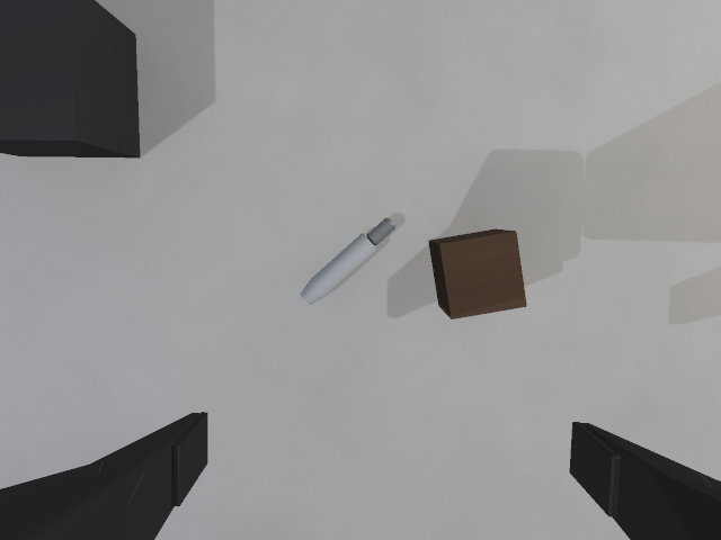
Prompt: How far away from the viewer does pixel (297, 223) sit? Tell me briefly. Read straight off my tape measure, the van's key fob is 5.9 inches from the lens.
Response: In camera coordinates, pixel (297, 223) has a depth of 7.7 inches.

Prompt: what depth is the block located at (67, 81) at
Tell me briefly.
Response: The distance from the camera to the block located at (67, 81) is 5.8 inches.

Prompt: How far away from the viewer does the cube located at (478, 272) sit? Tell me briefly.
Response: In camera coordinates, the cube located at (478, 272) has a depth of 6.8 inches.

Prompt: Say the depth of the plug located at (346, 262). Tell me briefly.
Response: The plug located at (346, 262) has a depth from the camera of 7.5 inches.

